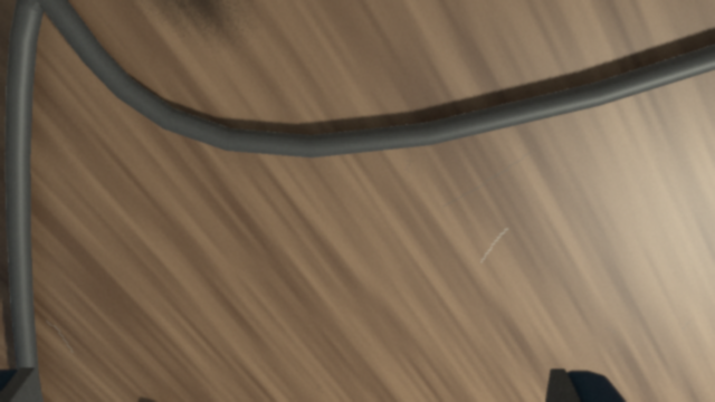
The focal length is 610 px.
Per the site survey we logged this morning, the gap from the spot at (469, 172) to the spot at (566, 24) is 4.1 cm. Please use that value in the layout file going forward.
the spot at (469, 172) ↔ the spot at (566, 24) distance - 4.1 cm.
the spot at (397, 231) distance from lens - 16.2 cm.
